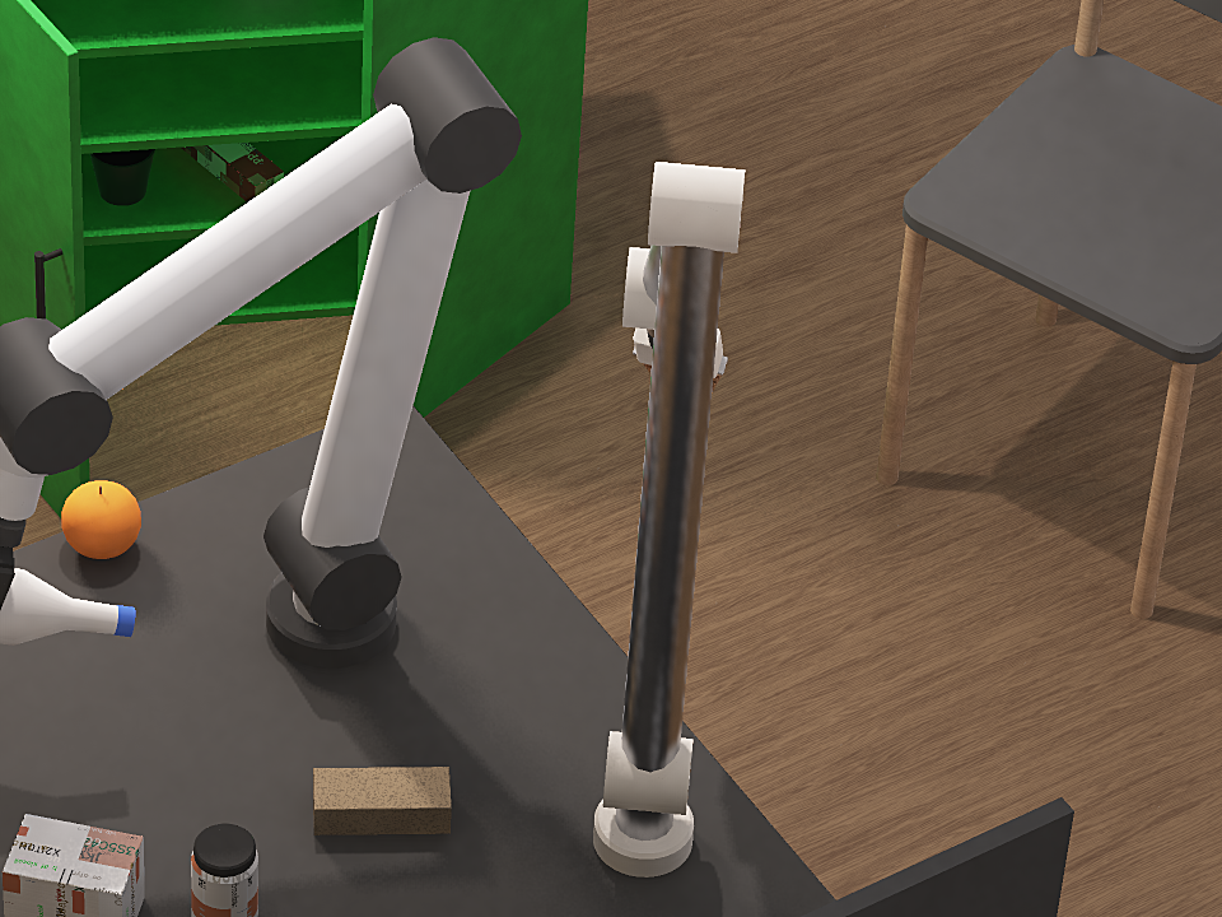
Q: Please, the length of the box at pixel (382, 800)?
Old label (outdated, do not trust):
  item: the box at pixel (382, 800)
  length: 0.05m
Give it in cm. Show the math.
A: Depth: about 523.4 cm
Edge pixels: (313, 801), (449, 800)
Size in the image = sqrt((449 - 313)^2 + (801 - 800)^2) = 136 px
Focal length: about 5240 px
Physical size = depth * size in the image / focal length = 523.4 * 136 / 5240 = 13.6 cm
